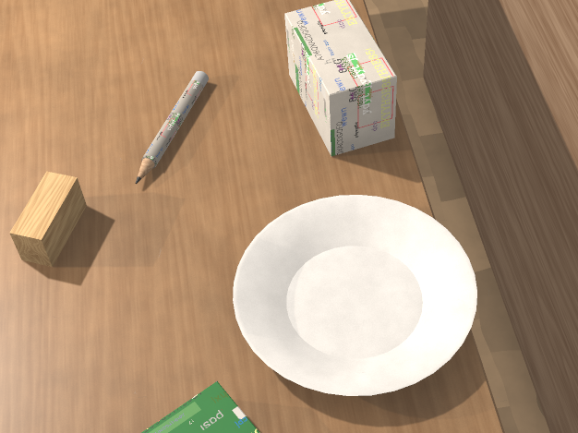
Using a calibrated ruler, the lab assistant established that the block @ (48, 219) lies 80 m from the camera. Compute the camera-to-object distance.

Roughly 80.1 cm. The 80 m figure must have the wrong number or unit.

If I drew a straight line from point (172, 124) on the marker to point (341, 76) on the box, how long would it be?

~16.8 cm

